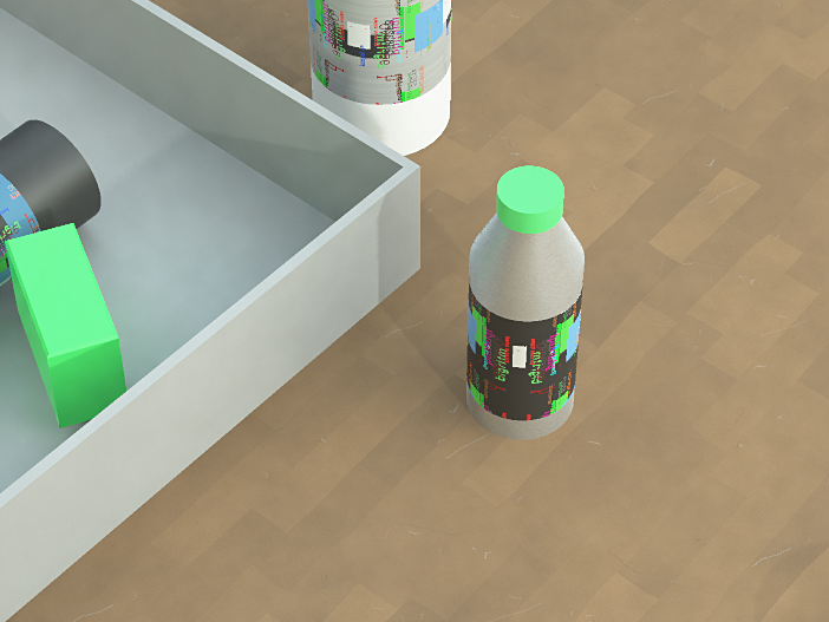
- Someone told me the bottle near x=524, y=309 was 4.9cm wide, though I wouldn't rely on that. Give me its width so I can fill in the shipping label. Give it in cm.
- About 5.1 centimeters
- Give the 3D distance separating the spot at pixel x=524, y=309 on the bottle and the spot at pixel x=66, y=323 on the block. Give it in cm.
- About 21.9 centimeters
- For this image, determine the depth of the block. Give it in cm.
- About 107.6 centimeters
